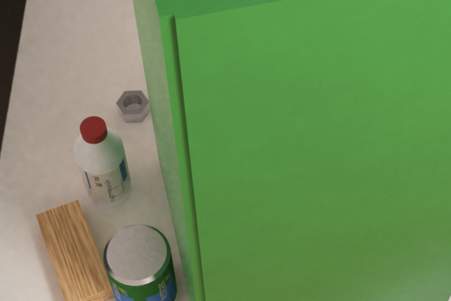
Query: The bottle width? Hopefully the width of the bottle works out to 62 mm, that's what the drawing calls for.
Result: 57 mm
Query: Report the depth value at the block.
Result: 1088 mm
